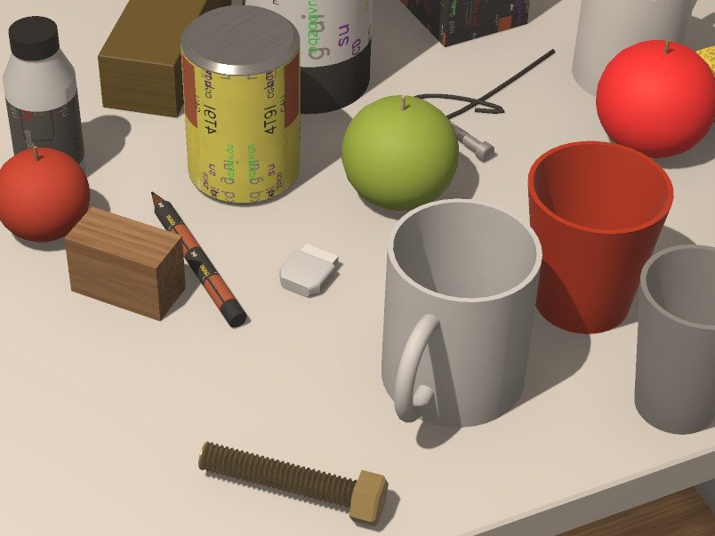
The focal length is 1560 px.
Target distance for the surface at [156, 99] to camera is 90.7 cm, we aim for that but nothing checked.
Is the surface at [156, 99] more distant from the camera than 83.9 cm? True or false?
true
